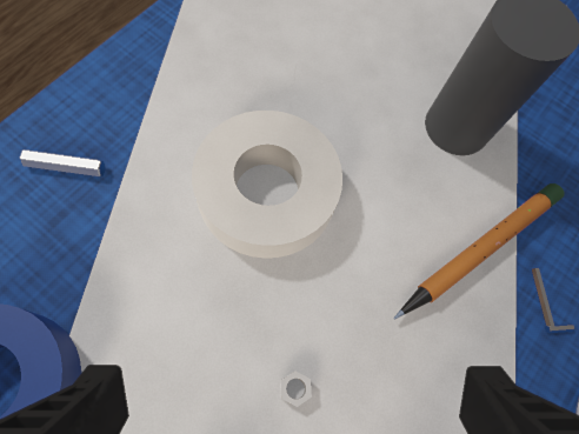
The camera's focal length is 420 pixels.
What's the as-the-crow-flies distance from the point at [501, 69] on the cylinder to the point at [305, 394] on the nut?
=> About 15.7 cm
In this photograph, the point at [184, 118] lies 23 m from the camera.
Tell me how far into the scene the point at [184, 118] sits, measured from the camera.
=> That 23 m doesn't fit this picture. I'd estimate 22.9 cm.
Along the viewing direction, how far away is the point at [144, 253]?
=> About 19.8 cm
